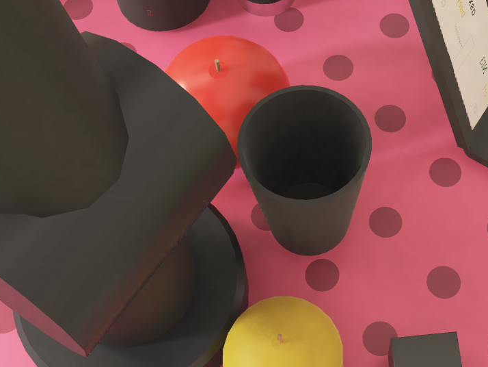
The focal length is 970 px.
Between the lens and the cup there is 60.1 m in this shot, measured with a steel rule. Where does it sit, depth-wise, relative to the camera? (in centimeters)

It looks closer to 60.1cm, so I'd double-check that 60.1 m.

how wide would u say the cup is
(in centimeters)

6.9cm

